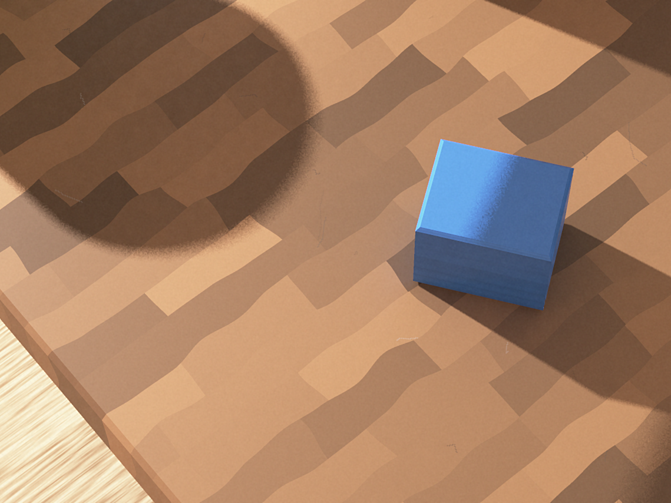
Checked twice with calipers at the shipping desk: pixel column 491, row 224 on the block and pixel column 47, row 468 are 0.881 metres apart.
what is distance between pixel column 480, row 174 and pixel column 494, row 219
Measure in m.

roughly 0.021 metres

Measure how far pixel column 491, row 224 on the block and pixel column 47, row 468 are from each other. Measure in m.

0.881 metres

